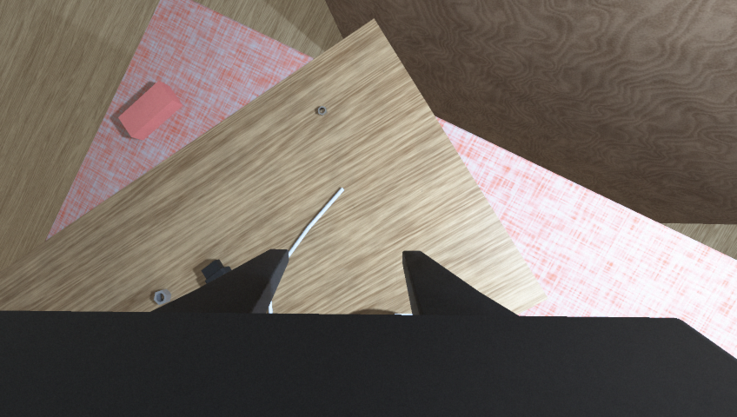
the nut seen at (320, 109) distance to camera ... 40.6 centimeters.
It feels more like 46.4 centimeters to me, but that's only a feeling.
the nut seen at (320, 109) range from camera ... 40.6 centimeters.
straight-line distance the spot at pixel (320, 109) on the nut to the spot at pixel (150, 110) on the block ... 21 centimeters.
